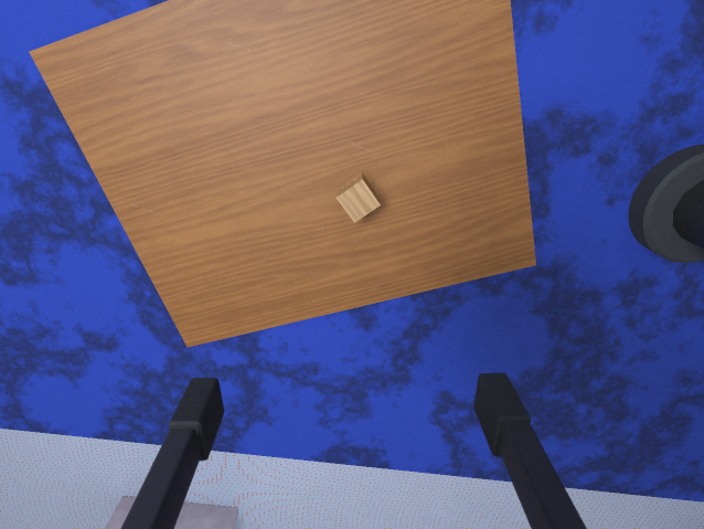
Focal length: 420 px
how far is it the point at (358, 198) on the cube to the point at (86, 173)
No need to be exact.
around 22 cm
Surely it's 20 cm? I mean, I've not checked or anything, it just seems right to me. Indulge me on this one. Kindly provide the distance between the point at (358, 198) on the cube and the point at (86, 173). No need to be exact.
around 22 cm
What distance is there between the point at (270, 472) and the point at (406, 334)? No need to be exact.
around 128 cm
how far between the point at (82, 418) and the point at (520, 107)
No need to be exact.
around 52 cm
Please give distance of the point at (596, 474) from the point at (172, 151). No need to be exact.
around 55 cm
